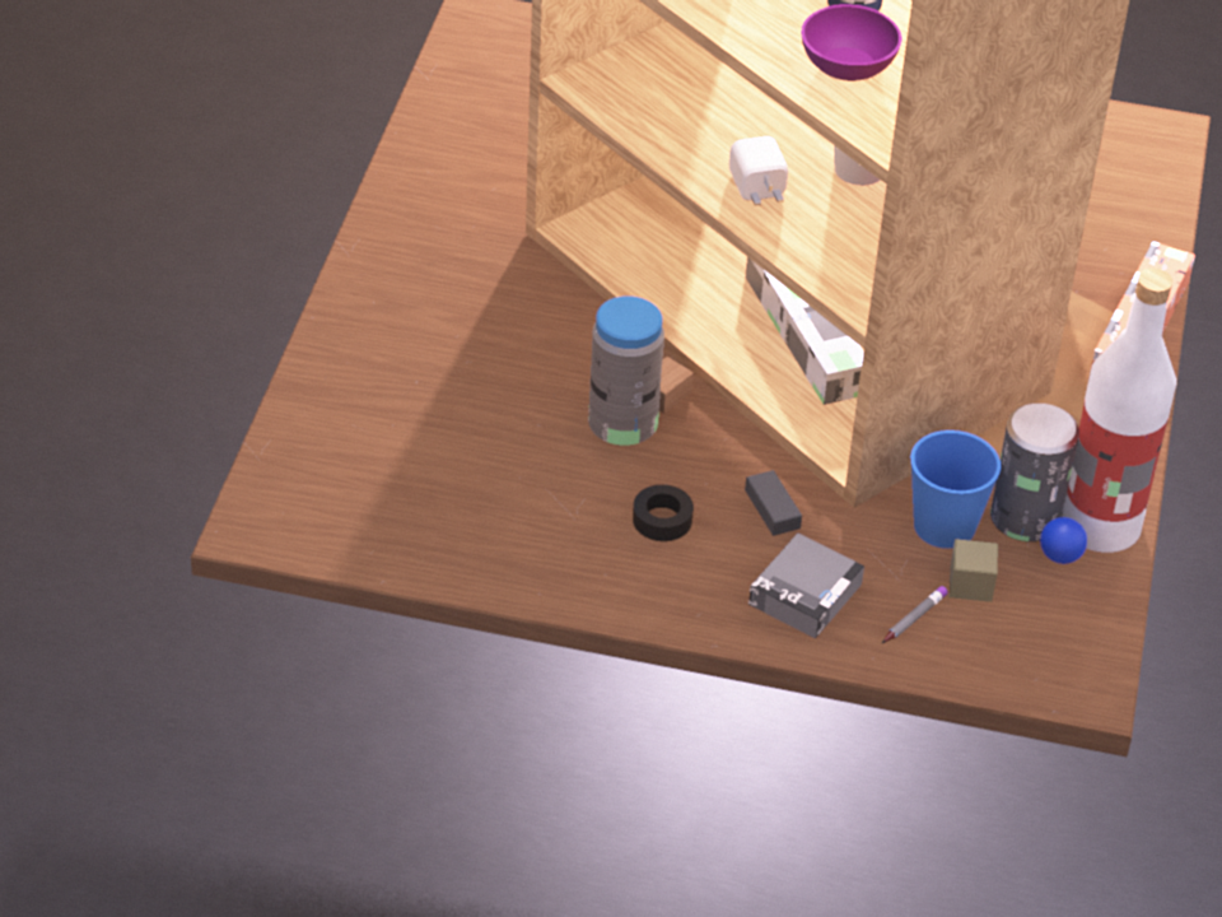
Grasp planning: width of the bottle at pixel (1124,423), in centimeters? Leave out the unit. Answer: 7
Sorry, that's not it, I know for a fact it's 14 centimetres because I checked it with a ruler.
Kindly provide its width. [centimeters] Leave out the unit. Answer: 14
